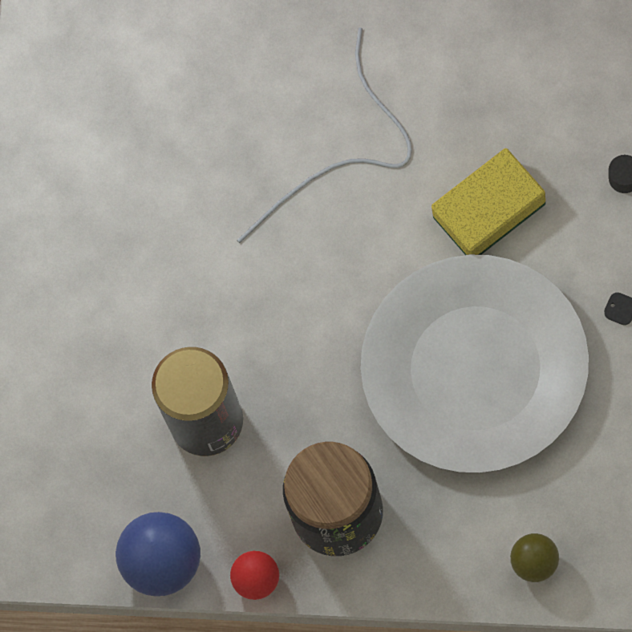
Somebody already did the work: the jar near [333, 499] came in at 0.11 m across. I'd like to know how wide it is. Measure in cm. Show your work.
True span ≈ 11.0 cm (from the question)
There's nothing to calculate: the width is 11.0 cm.
